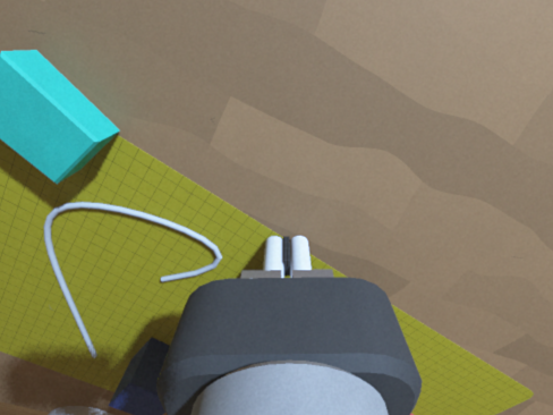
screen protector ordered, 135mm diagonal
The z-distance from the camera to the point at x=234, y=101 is 159mm.
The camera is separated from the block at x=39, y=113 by 143mm.
